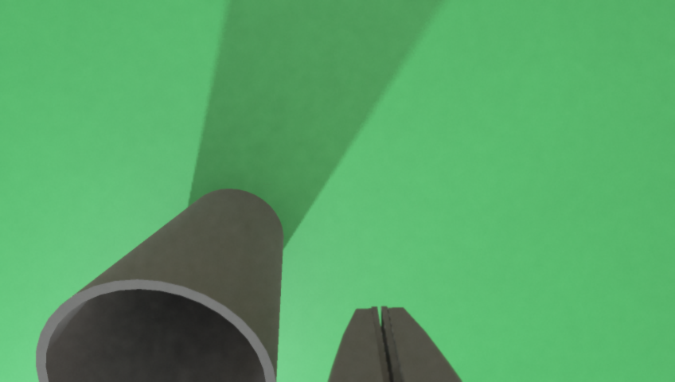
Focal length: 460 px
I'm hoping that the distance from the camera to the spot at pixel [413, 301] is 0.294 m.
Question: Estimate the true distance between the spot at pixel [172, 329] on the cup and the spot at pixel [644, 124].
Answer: Around 0.227 m, point to point.

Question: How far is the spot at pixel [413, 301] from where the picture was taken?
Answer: It's roughly 0.242 m from the lens.

